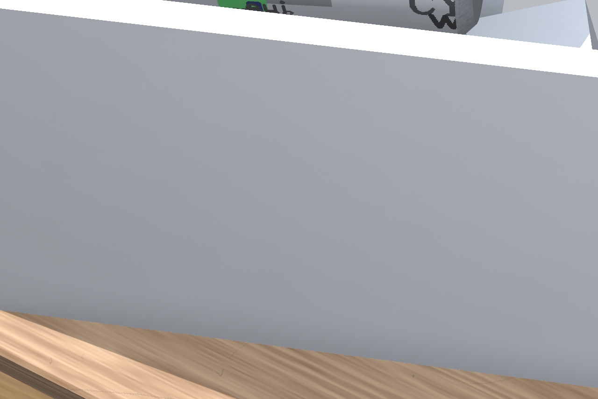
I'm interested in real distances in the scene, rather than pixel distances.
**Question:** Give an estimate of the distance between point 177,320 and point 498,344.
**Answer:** That's roughly 12 centimetres.

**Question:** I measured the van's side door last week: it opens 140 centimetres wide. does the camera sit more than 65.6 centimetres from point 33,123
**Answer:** no

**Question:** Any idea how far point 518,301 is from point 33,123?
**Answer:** I get 17.3 centimetres.

